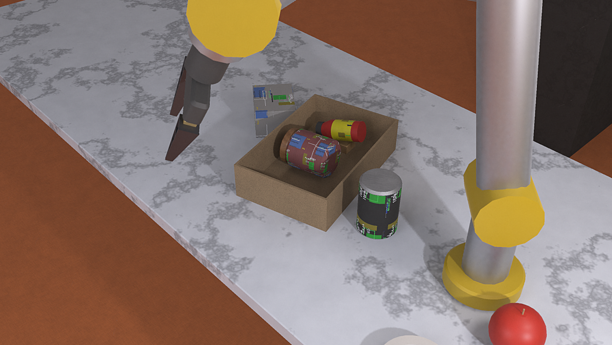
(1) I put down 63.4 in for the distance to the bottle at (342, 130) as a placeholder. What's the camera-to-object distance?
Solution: The camera is 51.4 in from the bottle at (342, 130).
